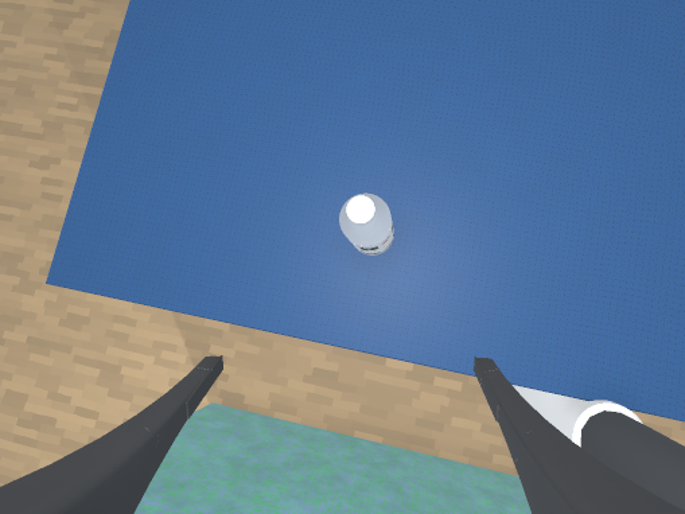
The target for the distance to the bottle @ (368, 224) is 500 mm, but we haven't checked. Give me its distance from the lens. I'd say 445 mm.
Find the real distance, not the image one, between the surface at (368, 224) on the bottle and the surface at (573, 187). I'd say 317 mm.
